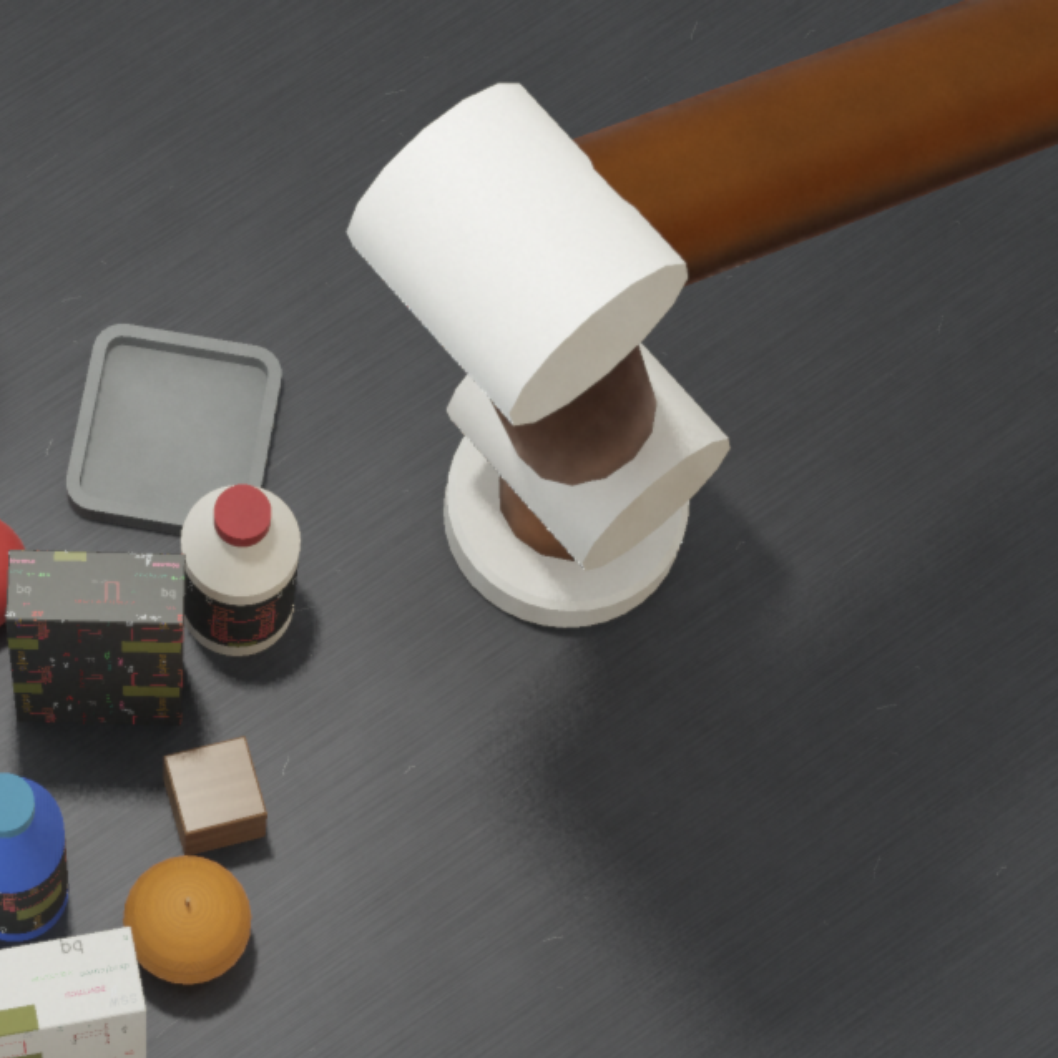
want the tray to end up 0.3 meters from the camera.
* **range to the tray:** 2.1 meters
